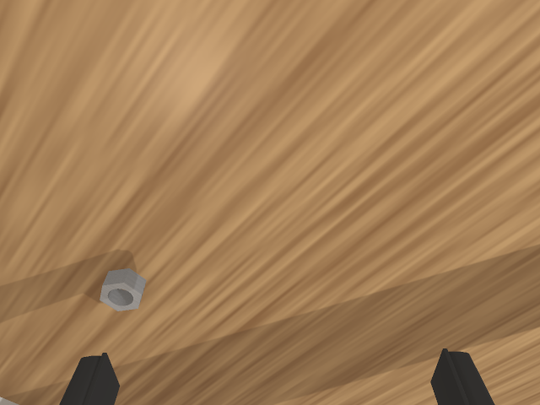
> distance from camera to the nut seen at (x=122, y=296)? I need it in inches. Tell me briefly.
The nut seen at (x=122, y=296) sits about 8.5 inches away.
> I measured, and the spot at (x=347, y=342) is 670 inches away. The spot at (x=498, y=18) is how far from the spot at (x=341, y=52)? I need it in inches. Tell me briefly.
Roughly 2.1 inches in a straight line.
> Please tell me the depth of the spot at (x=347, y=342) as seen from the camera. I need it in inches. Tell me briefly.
It looks closer to 9.7 inches, so I'd double-check that 670 inches.
